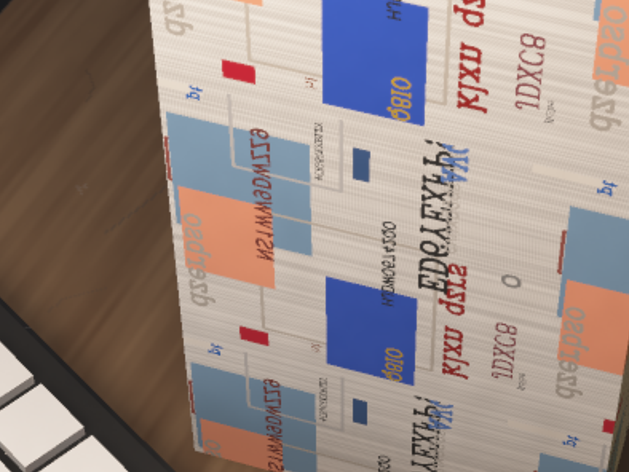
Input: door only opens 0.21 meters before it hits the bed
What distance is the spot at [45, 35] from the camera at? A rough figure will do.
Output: I'd say 0.56 meters.
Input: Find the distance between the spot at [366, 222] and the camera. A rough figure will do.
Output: 0.38 meters from the camera.
